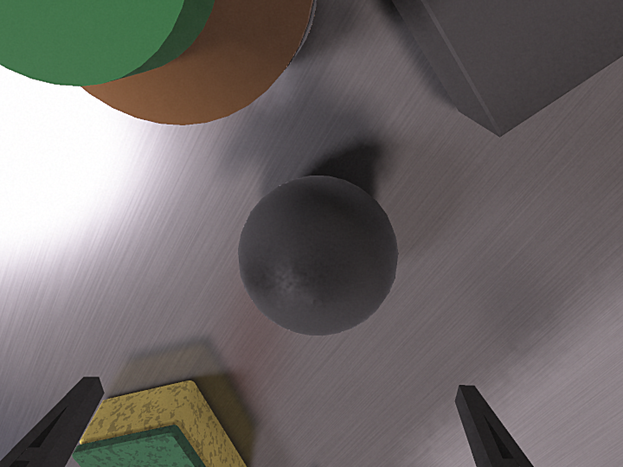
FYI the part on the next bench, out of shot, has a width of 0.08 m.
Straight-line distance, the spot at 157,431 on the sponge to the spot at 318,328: 0.114 m.
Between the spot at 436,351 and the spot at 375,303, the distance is 0.092 m.
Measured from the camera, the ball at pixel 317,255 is 0.118 m away.
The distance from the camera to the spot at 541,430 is 0.23 m.
